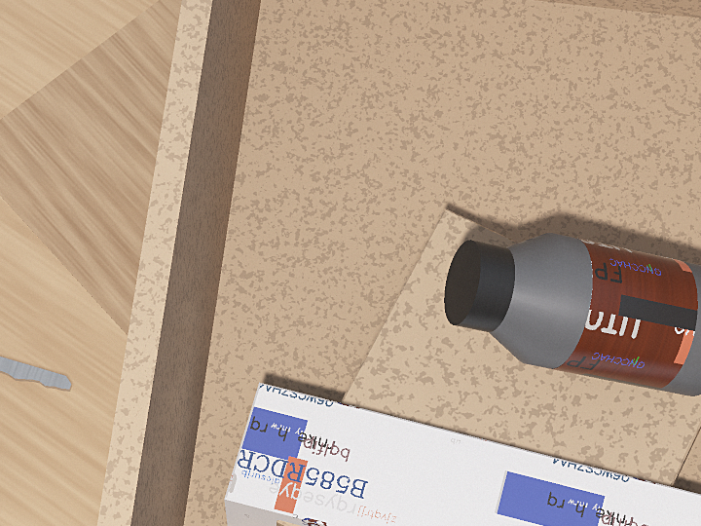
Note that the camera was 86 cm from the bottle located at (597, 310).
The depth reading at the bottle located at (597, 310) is 86 cm.
